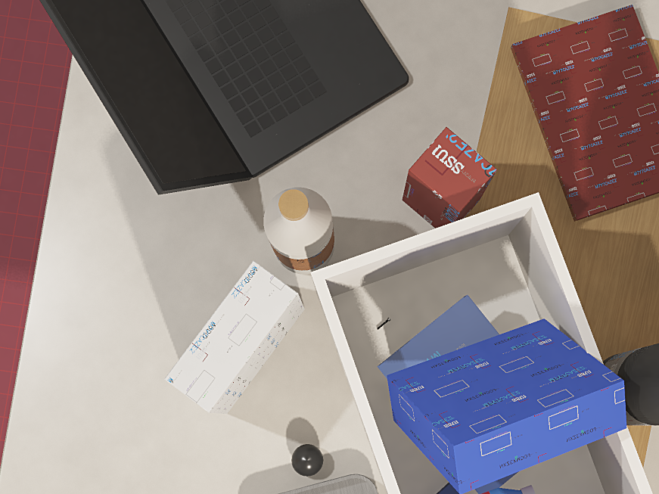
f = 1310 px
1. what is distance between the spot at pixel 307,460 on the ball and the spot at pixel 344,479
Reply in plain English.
The 3D distance between the spot at pixel 307,460 on the ball and the spot at pixel 344,479 comes to 0.05m.
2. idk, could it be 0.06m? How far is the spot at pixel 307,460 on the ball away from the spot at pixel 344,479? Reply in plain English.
The Euclidean distance from the spot at pixel 307,460 on the ball to the spot at pixel 344,479 measures 0.05m.
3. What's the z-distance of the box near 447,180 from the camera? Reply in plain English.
The range from the camera to the box near 447,180 is 1.43m.
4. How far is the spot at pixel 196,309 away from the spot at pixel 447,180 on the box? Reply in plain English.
The segment joining the spot at pixel 447,180 on the box and the spot at pixel 196,309 has a length of 0.38m.
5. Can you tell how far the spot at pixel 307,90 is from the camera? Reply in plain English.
Along the camera's viewing axis, the spot at pixel 307,90 is 1.64m out.
